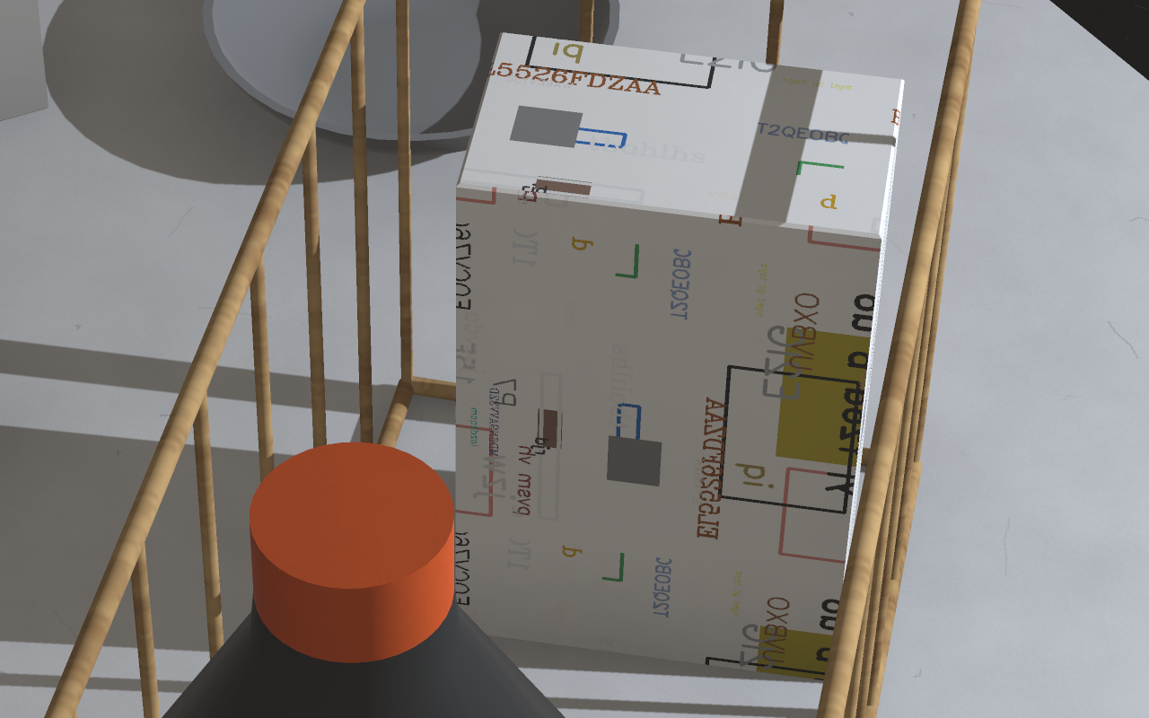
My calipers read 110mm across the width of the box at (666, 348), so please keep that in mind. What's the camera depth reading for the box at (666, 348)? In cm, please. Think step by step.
Physical size = 11.0 cm (given)
Endpoints: (456, 333), (870, 380)
Size in pixels = sqrt((870 - 456)^2 + (380 - 333)^2) = 417 px
Focal length: about 3450 px
Depth = focal length * physical size / size in pixels = 3450 * 11.0 / 417 = 91.0 cm
